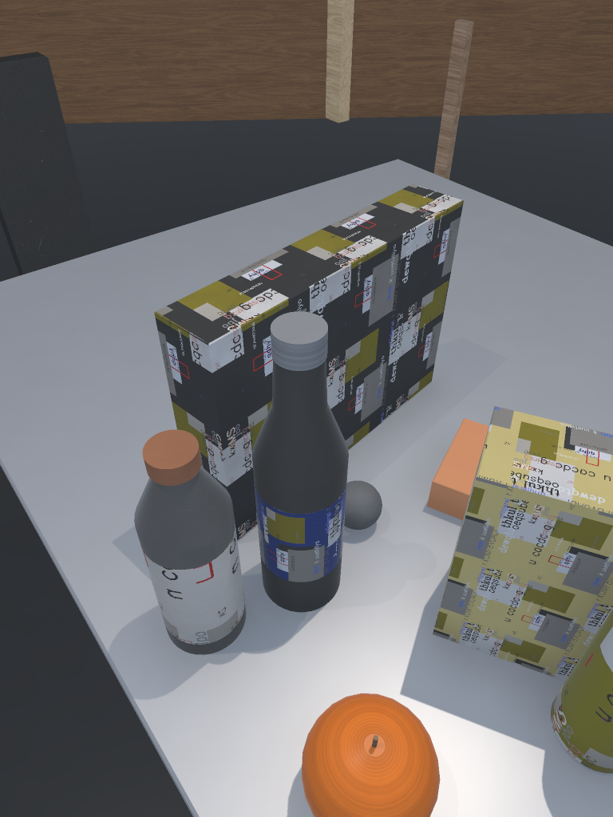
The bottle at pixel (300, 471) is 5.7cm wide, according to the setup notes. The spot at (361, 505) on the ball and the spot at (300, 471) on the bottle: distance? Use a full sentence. The 3D distance between the spot at (361, 505) on the ball and the spot at (300, 471) on the bottle comes to 14cm.
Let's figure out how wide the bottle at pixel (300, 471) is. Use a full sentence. The span of the bottle at pixel (300, 471) from edge to edge is 5.7cm.
